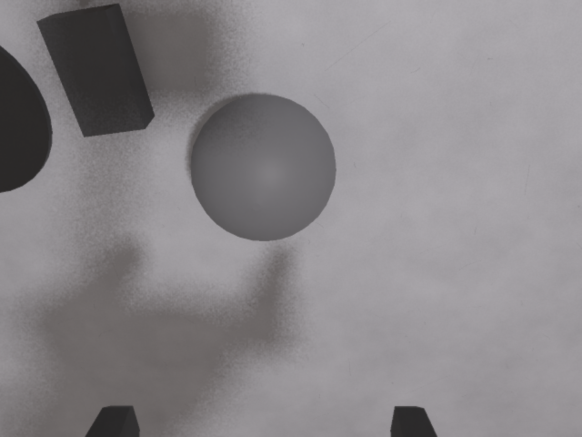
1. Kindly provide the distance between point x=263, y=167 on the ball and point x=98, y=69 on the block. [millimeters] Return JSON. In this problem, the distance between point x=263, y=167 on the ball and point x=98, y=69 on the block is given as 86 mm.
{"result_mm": 86}
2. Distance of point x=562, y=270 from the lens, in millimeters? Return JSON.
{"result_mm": 267}
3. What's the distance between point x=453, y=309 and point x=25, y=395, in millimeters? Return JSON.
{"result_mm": 302}
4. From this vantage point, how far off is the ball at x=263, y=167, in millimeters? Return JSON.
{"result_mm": 176}
